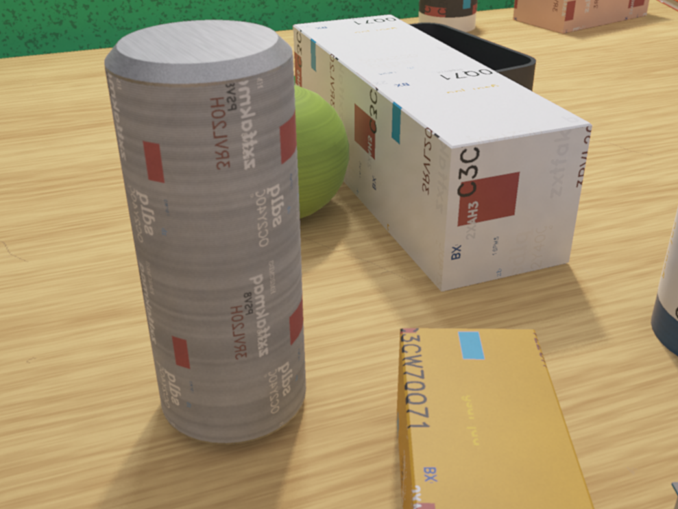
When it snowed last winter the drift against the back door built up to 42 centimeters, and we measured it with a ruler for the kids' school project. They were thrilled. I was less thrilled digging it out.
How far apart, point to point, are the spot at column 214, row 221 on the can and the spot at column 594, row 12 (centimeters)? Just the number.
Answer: 62.7
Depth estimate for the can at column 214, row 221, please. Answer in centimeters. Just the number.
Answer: 21
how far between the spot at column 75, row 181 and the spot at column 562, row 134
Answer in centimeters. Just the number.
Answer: 28
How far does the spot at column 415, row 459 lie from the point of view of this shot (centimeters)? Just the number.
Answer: 20.1
